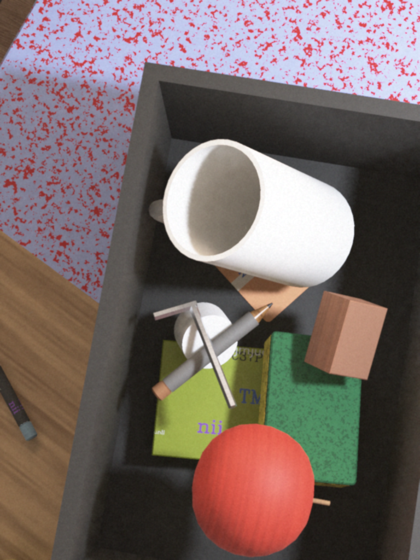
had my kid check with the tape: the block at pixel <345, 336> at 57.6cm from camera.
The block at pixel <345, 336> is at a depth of 57.6cm.
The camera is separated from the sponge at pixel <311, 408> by 60.5cm.
